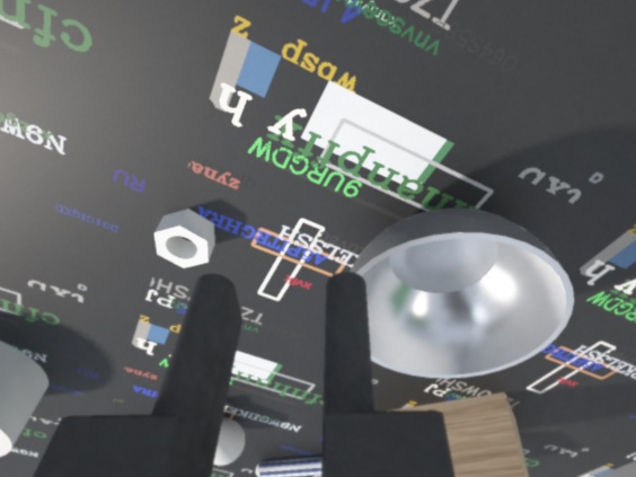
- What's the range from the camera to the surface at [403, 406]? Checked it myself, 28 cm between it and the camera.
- Depth: 28 cm.
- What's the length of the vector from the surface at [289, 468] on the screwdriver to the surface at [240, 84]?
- 29.2 cm
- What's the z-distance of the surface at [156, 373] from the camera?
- That's 27.9 cm.
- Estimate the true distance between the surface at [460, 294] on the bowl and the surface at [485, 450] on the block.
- 10.4 cm
